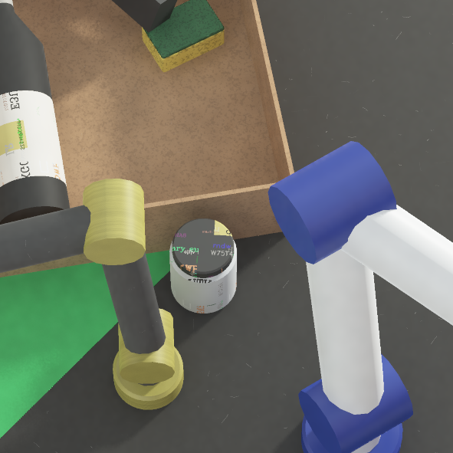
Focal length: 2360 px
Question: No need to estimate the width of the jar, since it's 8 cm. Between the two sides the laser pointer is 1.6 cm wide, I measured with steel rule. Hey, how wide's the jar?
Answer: 8 cm

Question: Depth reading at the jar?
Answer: 284 cm

